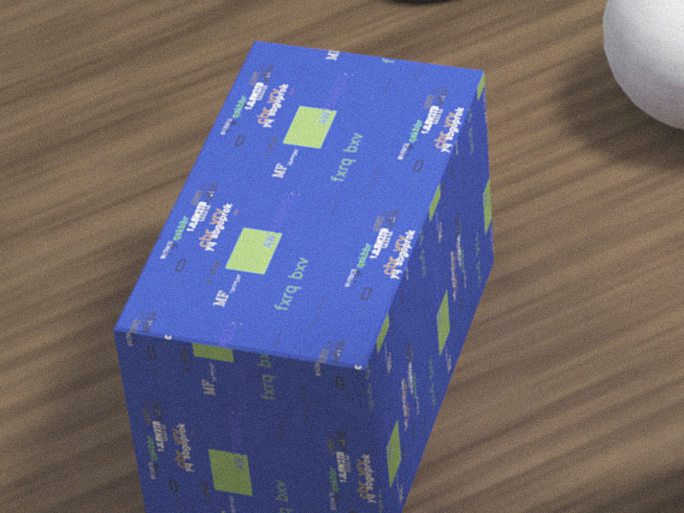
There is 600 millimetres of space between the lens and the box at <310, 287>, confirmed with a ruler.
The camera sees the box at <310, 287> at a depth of 600 millimetres.
